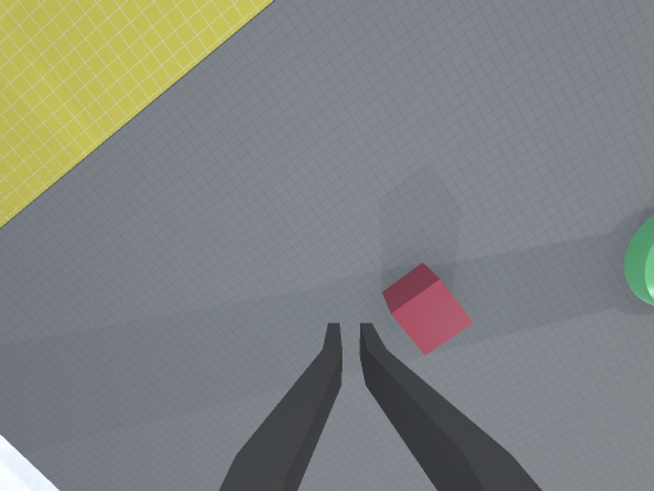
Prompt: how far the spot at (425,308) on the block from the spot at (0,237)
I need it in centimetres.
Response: 35.3 cm

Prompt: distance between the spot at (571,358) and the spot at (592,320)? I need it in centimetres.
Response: 3.9 cm

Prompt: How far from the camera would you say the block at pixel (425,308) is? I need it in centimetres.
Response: 21.6 cm

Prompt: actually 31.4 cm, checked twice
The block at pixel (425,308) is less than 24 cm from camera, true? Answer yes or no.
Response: No

